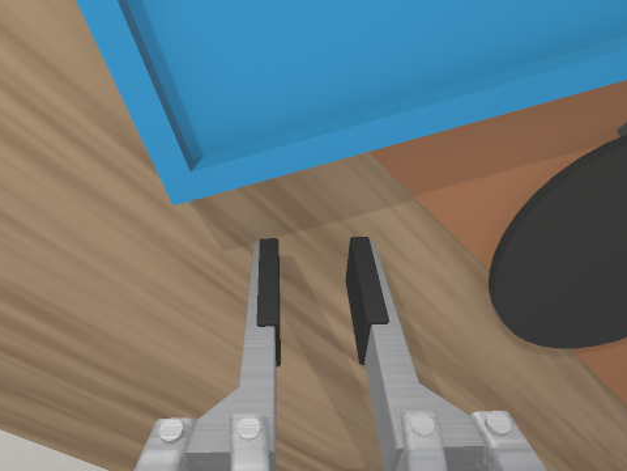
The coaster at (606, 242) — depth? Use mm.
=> 154 millimetres
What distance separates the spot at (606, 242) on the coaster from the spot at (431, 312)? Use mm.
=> 60 millimetres
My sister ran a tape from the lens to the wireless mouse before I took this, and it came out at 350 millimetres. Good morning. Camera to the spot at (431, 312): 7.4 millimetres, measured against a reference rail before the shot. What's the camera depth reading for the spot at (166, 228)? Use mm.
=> 132 millimetres
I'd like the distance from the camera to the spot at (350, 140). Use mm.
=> 113 millimetres
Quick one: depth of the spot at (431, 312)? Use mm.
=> I think there's been a mix-up: it looks like 169 millimetres, not 7.4 millimetres.
